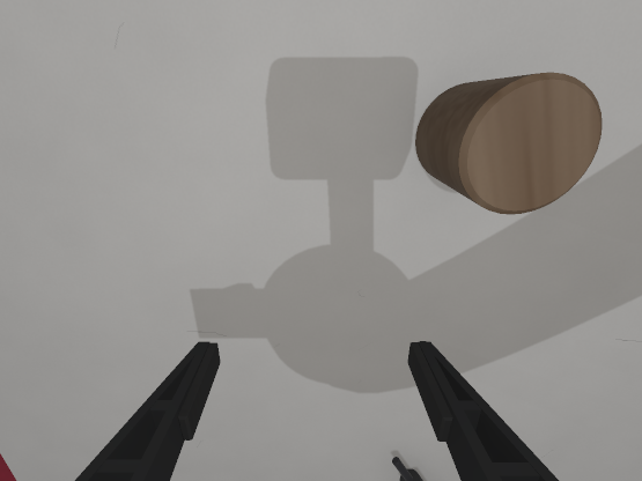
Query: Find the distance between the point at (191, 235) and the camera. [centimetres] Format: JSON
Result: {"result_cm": 11.7}
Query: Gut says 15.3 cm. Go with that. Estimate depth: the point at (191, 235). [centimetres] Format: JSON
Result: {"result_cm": 11.7}
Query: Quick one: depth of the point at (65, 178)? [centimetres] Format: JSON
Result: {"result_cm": 10.8}
